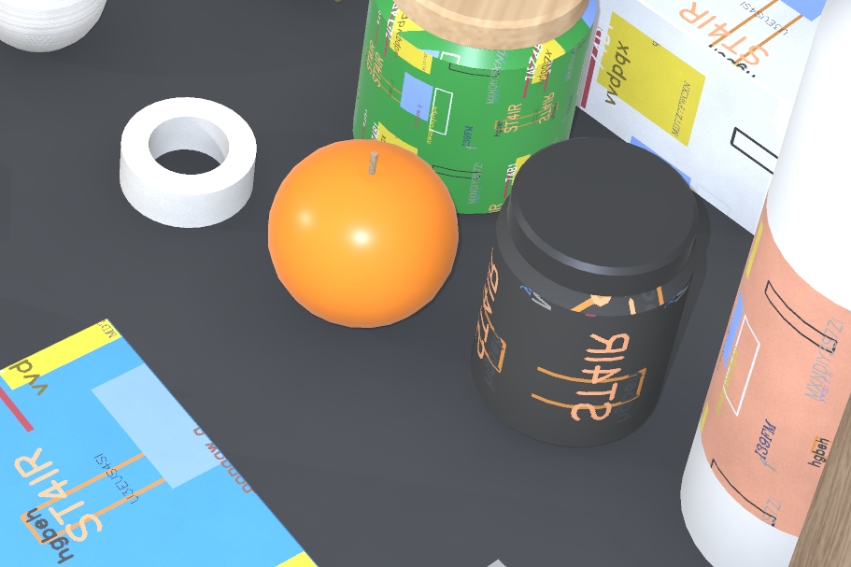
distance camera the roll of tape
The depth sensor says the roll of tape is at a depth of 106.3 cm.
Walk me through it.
Distance = 106.3 cm, as given
Answer: 106.3 cm
